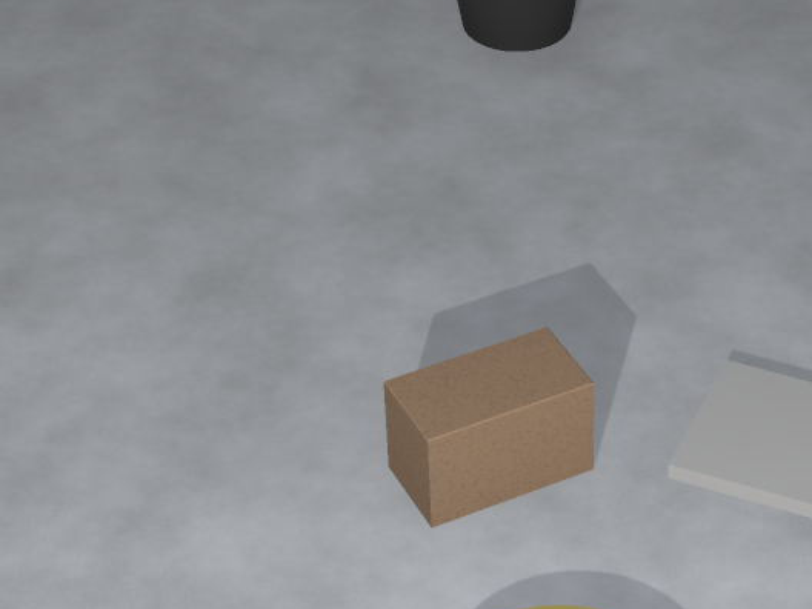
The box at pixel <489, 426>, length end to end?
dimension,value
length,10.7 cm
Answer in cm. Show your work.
Real size ≈ 10.7 cm (your figure)
Answer: 10.7 cm
